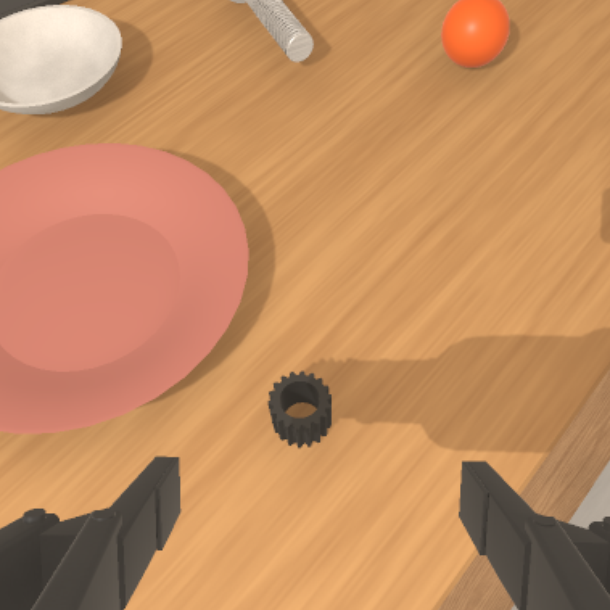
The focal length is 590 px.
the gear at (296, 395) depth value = 27.3 centimeters
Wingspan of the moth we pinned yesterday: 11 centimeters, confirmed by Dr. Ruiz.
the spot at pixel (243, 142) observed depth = 38 centimeters
